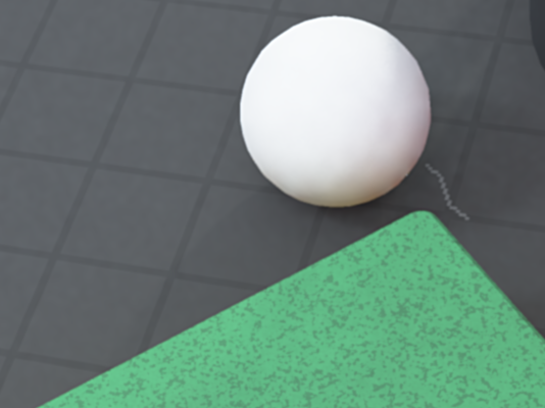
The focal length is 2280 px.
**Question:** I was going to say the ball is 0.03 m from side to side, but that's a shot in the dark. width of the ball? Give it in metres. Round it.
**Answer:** Around 0.04 m, I'd say.

